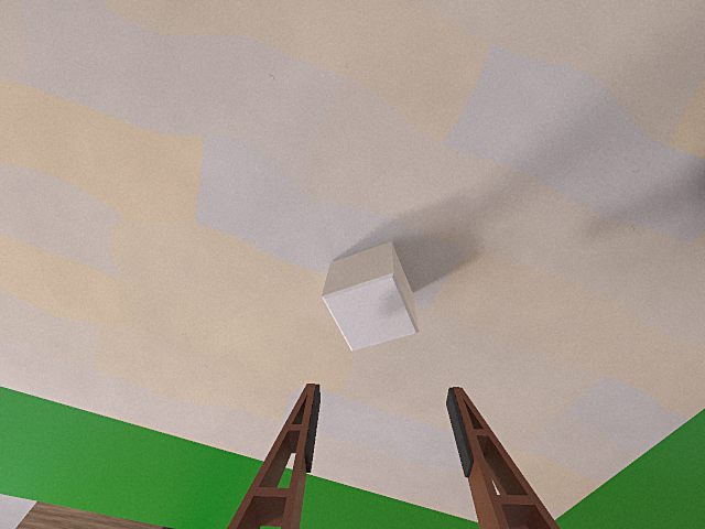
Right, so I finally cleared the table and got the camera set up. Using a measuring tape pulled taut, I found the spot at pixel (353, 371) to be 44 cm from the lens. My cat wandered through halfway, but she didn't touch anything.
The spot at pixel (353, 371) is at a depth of 44 cm.
